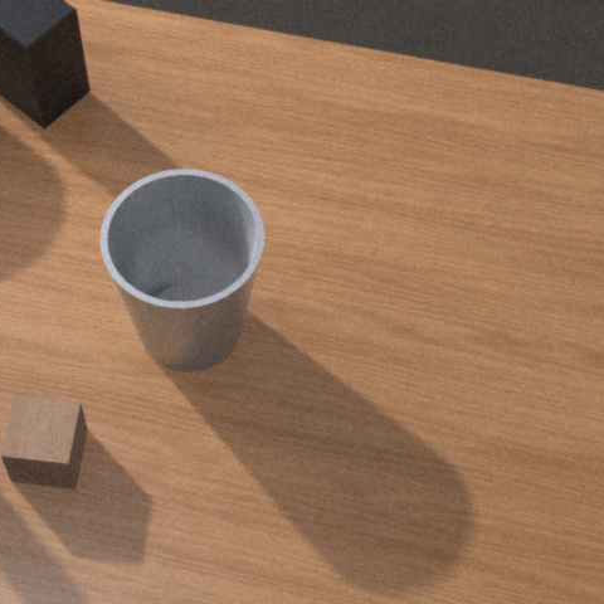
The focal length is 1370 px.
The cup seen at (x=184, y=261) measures 6.6 cm across.
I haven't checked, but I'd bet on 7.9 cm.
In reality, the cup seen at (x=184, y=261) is 6.6 cm wide.
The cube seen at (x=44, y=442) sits 58.1 cm from the camera.
